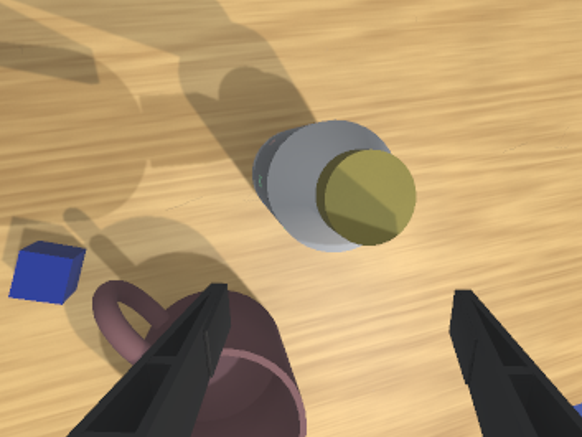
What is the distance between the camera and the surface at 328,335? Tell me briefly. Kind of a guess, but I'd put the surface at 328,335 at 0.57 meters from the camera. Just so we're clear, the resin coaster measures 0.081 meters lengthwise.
0.28 meters.
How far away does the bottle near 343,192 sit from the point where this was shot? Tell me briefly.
Close to 0.131 meters.
